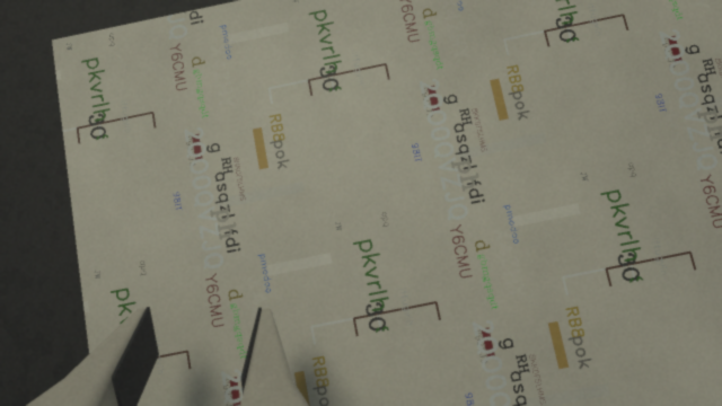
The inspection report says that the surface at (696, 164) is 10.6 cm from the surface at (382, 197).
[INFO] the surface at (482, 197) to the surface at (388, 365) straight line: 6.4 cm
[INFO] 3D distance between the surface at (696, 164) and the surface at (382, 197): 10.6 cm
